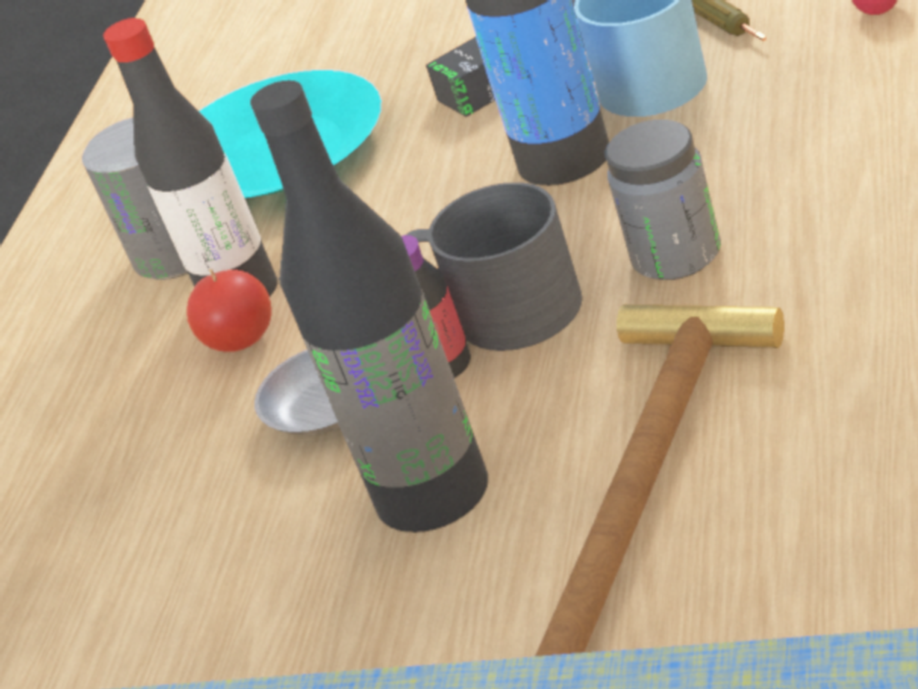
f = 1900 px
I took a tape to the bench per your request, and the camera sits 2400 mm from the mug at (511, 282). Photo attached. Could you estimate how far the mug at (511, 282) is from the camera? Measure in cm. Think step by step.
Depth = 240.0 cm (your figure)
There's nothing to calculate: the depth is 240.0 cm.
